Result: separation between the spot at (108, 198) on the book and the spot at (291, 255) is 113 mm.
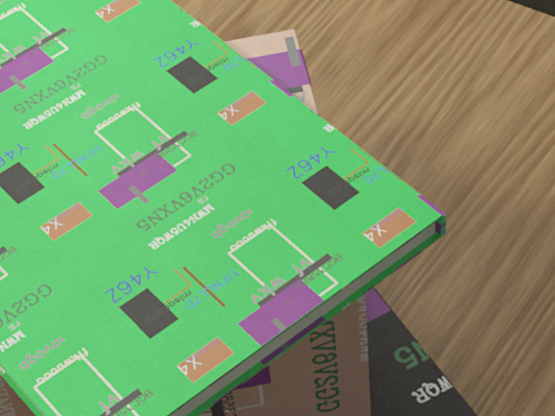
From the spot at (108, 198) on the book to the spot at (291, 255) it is 113 mm.
